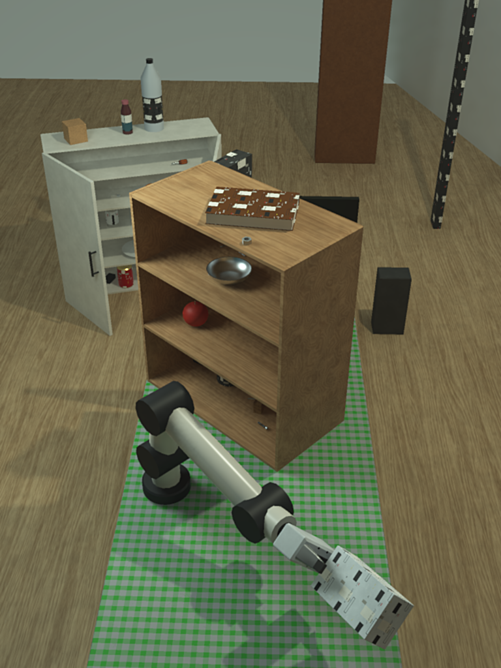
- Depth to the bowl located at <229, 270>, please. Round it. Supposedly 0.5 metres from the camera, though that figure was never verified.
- 2 metres
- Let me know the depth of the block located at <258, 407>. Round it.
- 2.1 metres
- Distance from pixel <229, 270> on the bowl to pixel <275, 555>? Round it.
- 0.7 metres
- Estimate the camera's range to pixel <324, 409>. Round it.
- 2 metres
